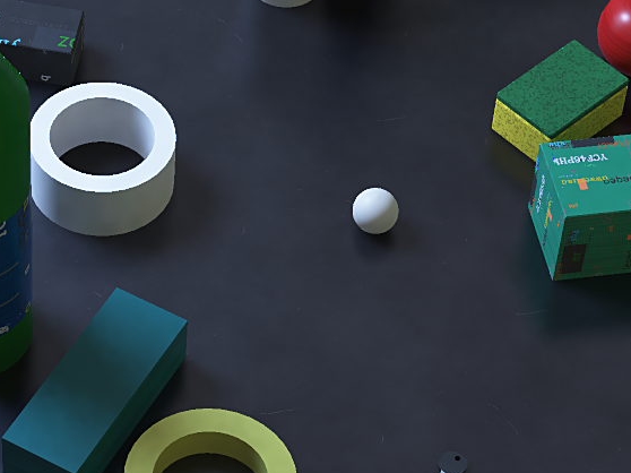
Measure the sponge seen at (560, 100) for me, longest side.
around 0.1 m
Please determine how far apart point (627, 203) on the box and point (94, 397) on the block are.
Close to 0.4 m.
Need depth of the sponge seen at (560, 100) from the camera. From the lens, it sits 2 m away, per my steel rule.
The stated value is 2 m.
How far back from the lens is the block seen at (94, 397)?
It's 1.8 m away.
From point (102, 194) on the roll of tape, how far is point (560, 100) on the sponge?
It comes to 0.3 m.
